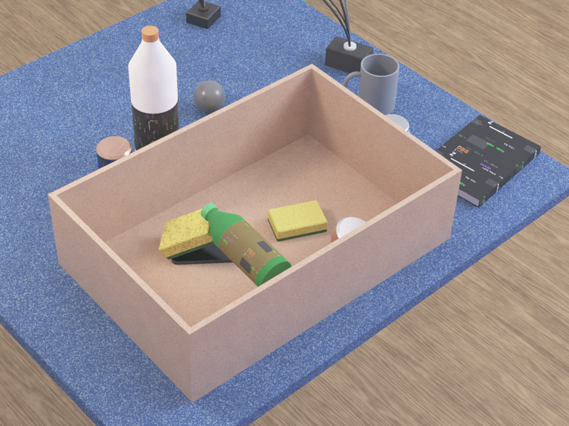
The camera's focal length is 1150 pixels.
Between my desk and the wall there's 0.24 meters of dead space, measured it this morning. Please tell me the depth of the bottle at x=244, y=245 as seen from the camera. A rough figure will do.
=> 1.9 meters.
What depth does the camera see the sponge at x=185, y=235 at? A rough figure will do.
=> 2 meters.
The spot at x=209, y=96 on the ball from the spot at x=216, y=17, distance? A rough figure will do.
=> 0.4 meters.
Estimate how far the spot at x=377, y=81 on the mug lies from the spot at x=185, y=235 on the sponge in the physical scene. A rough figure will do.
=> 0.6 meters.
